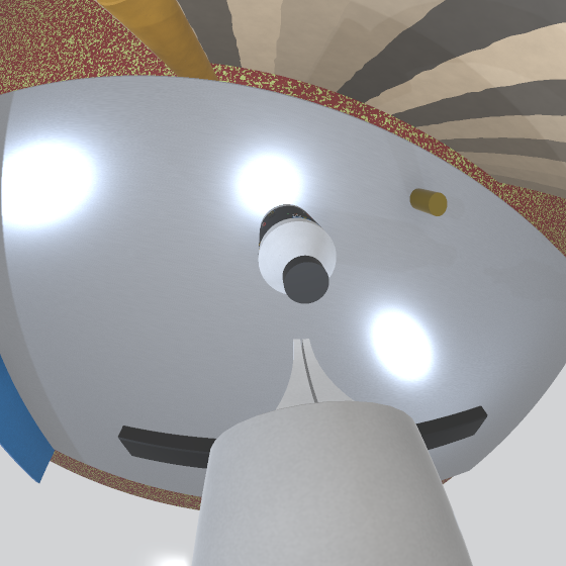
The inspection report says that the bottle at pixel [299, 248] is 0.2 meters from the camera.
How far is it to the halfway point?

0.1 meters

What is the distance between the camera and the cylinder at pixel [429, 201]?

0.279 meters

